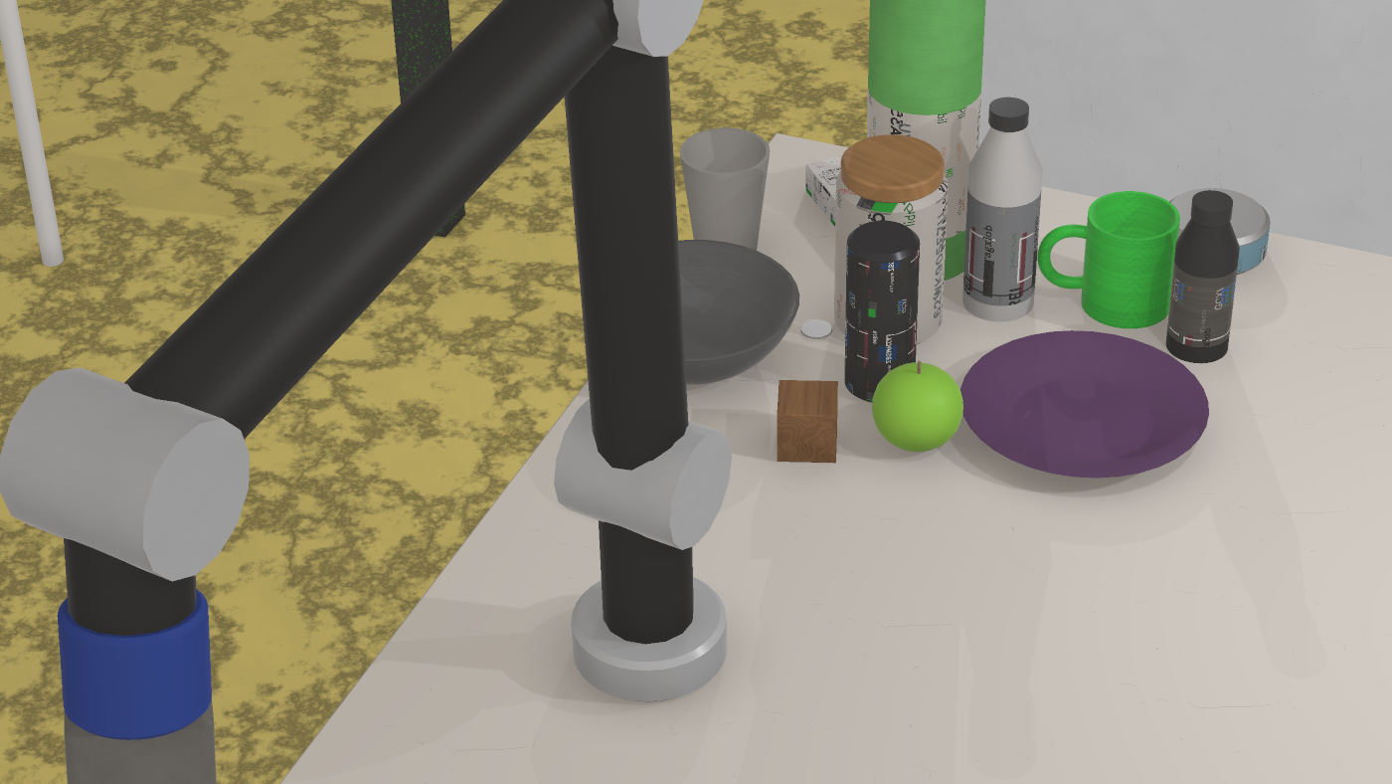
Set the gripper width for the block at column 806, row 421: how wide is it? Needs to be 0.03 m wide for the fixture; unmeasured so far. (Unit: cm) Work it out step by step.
Depth ≈ 199.9 cm
Opposite edges: (776, 420), (836, 422)
Apparent size = √((836 - 776)² + (422 - 420)²) = 60 px
Focal length ≈ 2770 px
Real size = depth · apparent size / focal length = 199.9 · 60 / 2770 = 4.3 cm
